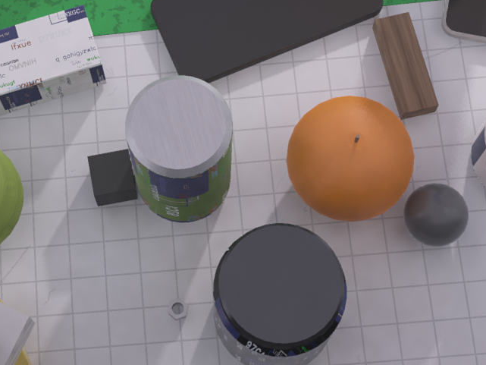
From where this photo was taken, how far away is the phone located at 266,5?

87 centimetres

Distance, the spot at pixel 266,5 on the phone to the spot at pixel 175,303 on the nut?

23 centimetres

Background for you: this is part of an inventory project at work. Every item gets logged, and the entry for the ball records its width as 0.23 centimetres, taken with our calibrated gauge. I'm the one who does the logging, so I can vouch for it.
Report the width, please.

About 4 centimetres, going by the photo. Is 0.23 centimetres a typo?

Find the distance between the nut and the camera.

81 centimetres

